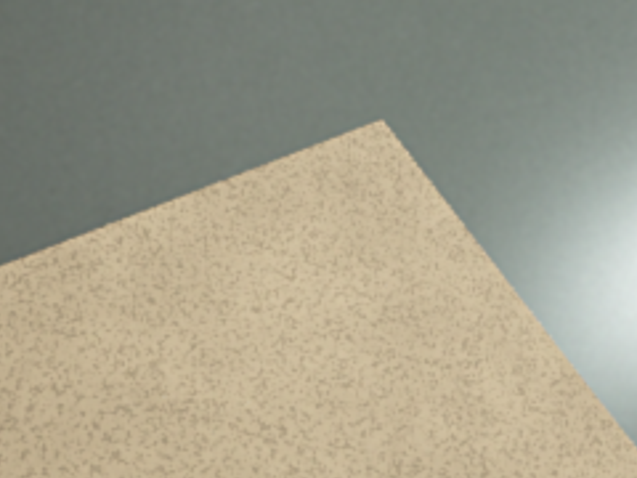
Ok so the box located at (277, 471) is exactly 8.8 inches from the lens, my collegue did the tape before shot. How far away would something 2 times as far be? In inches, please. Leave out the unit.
17.6
